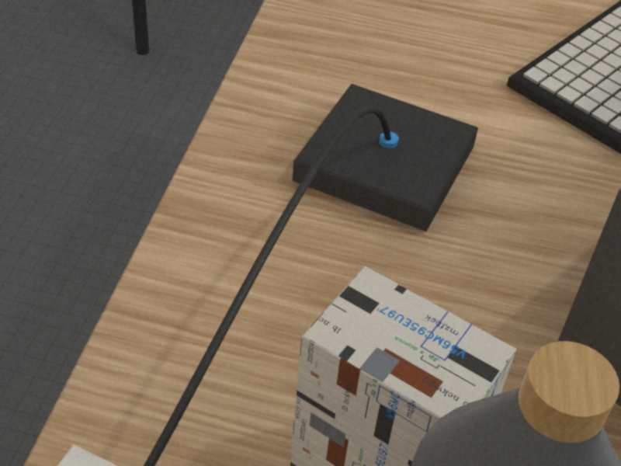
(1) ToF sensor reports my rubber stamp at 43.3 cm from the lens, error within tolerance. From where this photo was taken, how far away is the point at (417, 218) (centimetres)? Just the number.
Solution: 78.9
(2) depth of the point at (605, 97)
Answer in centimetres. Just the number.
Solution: 90.4
